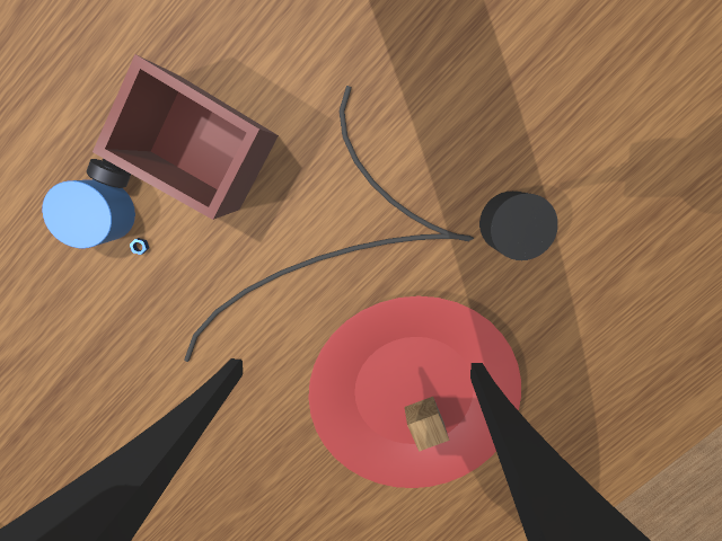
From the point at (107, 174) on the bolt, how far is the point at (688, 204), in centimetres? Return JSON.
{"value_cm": 50.4}

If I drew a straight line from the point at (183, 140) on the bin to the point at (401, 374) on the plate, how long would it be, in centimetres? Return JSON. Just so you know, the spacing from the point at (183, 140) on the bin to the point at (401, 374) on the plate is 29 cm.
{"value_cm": 29}

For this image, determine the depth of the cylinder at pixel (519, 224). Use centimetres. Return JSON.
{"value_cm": 35.3}

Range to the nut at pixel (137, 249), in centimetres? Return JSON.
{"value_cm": 39.4}

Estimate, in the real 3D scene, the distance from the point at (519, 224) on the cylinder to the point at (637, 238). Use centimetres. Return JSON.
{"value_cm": 13.1}

